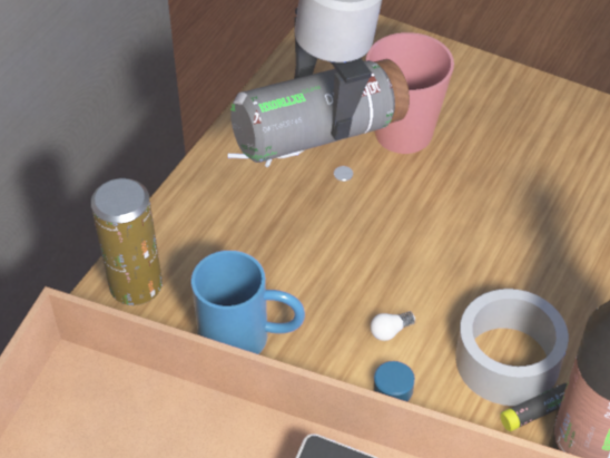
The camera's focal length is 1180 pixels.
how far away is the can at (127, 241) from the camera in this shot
~108 cm.

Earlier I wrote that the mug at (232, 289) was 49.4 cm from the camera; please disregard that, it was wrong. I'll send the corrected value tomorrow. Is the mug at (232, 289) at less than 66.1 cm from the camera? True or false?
False.

